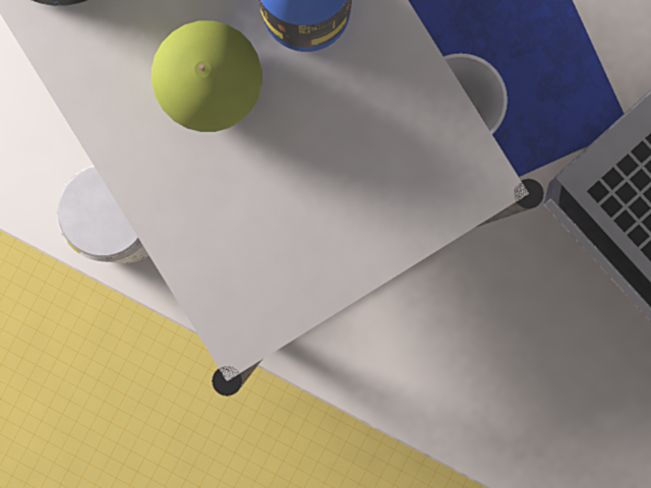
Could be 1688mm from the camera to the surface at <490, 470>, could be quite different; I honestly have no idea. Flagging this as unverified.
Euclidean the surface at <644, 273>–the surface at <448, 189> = 626mm
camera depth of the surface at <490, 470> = 1379mm
